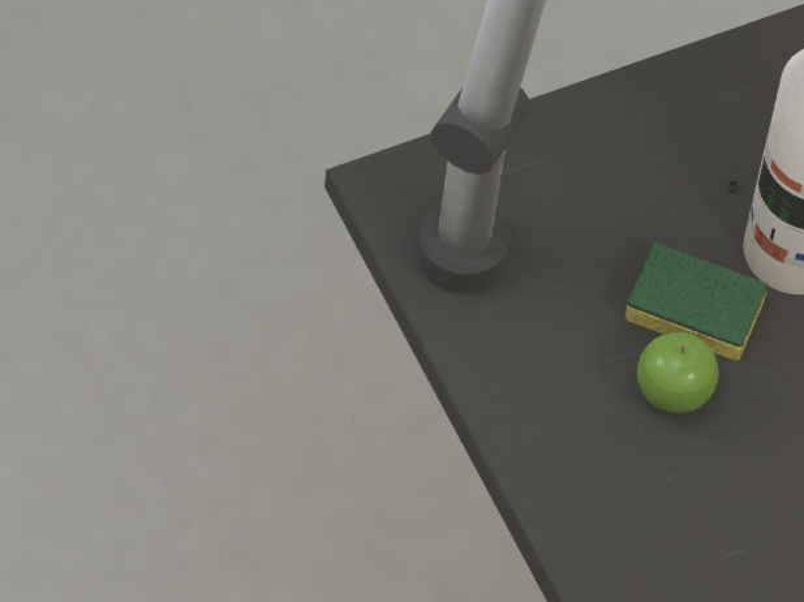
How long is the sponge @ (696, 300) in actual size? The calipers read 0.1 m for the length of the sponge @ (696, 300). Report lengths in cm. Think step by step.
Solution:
Actual span ~ 10.0 cm (from the question)
There's nothing to calculate: the length is 10.0 cm.
